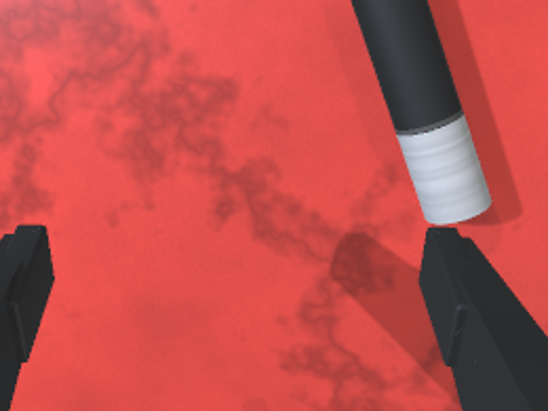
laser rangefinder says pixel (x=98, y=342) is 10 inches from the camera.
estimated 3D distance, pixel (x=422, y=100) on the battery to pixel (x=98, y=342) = 5 inches
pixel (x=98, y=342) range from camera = 10 inches
